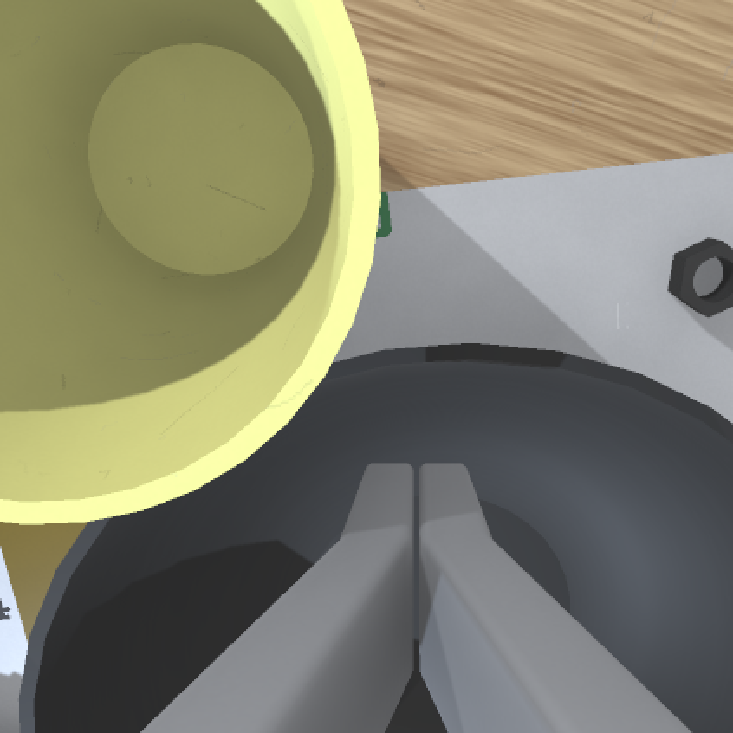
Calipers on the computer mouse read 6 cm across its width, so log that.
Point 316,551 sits 20.8 cm from the camera.
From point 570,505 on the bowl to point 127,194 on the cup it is 13.4 cm.
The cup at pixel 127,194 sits 18.5 cm from the camera.
